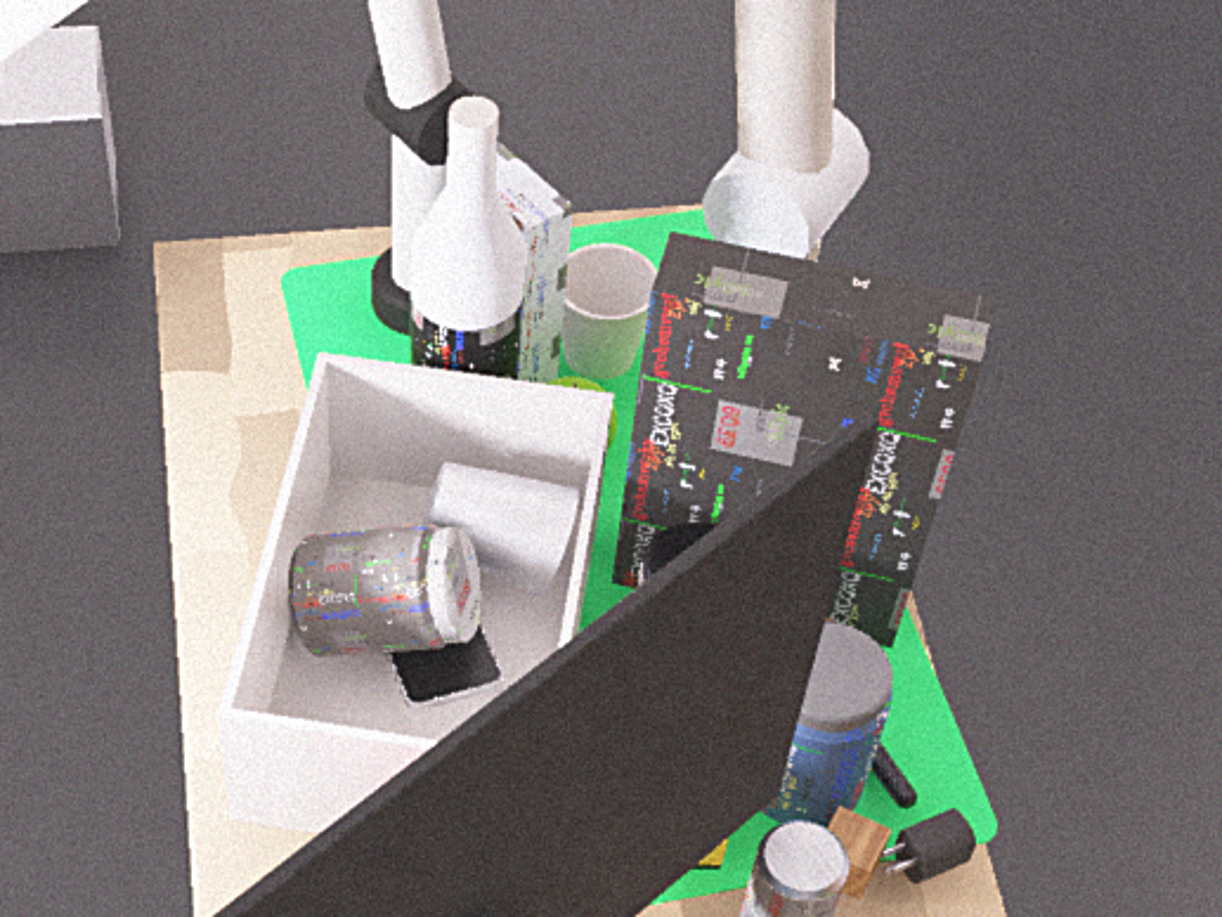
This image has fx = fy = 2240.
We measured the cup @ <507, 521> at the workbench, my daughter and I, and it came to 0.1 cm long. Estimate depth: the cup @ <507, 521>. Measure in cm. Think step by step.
0.1 cm can't be right, so I'll go by the picture.
Real size ≈ 9.6 cm
Edges: (430, 495), (565, 545)
Apparent size = sqrt((565 - 430)^2 + (545 - 495)^2) = 144 px
Distance from the camera = focal length * real size / apparent size = 2240 * 9.6 / 144 = 149.3 cm
